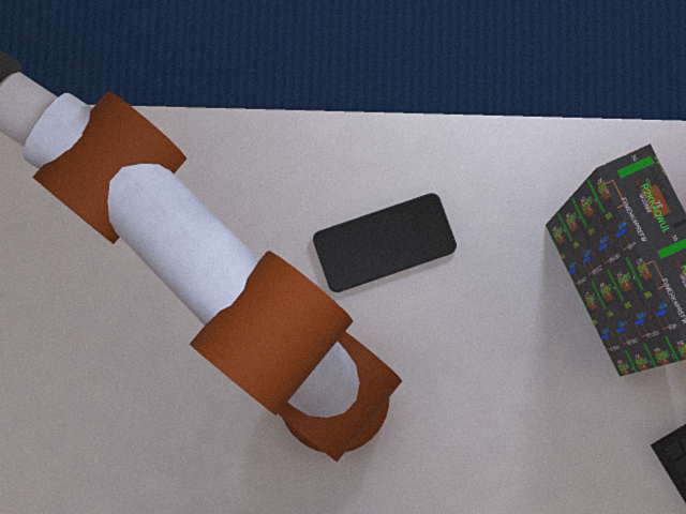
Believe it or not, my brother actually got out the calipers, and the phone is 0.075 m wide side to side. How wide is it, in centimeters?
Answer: 7.5 centimetres
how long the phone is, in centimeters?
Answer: approximately 15.8 centimetres
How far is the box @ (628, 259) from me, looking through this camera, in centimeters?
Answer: approximately 117 centimetres
